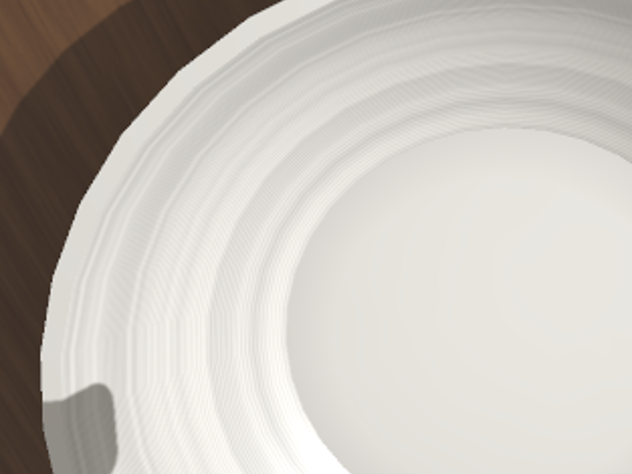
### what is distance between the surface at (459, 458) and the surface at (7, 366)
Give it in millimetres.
85 mm

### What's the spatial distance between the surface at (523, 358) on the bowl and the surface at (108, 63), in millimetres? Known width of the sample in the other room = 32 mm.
88 mm

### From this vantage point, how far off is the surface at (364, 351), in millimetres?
211 mm

